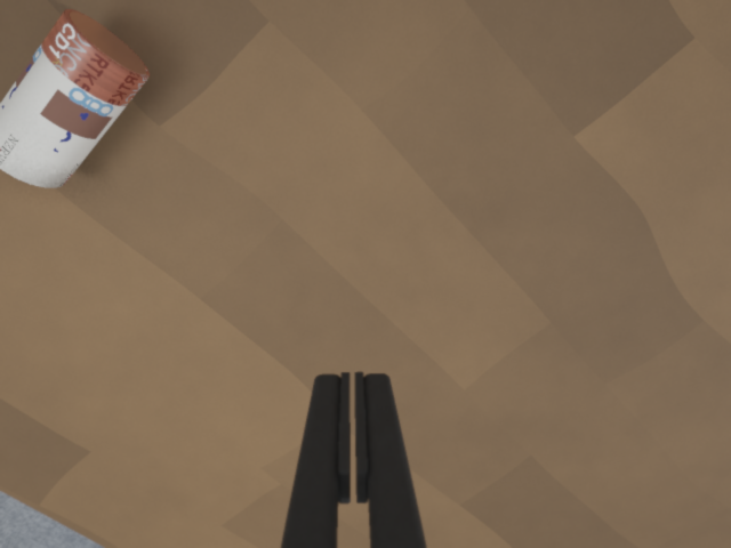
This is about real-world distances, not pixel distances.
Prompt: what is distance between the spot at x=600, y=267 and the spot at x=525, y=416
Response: 0.079 m.

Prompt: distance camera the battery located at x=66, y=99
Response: 0.131 m.

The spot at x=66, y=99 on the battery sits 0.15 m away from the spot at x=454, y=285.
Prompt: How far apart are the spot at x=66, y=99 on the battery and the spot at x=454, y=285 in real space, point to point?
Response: 0.15 m.

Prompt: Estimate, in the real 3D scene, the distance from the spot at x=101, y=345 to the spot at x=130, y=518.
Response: 0.11 m.

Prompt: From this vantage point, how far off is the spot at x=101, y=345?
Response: 0.197 m.

